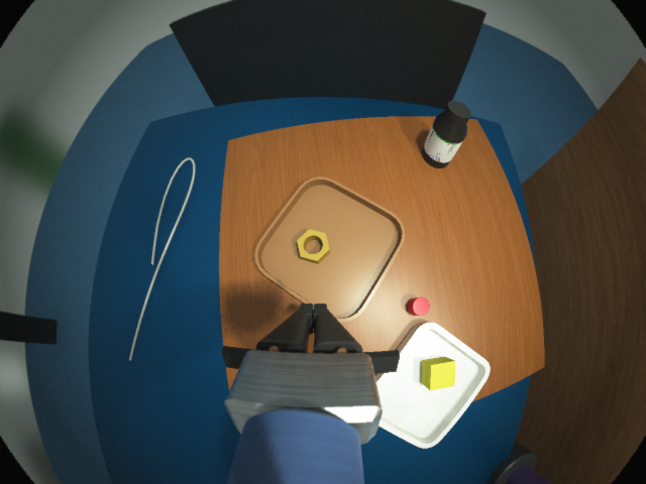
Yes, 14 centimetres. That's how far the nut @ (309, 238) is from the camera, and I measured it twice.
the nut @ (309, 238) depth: 14 centimetres
